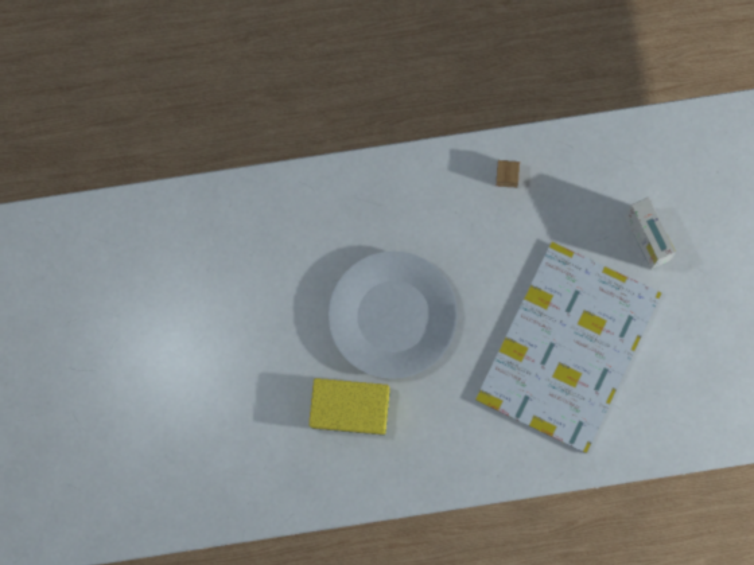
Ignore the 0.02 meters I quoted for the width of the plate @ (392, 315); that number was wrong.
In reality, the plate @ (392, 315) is 0.17 meters wide.
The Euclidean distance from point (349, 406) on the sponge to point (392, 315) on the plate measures 0.14 meters.
